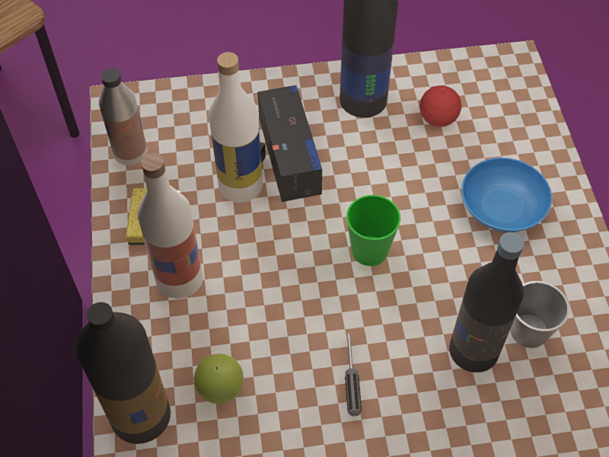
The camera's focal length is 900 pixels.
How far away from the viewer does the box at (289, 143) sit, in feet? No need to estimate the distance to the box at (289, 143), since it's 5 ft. 5
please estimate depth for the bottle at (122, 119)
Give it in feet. 5
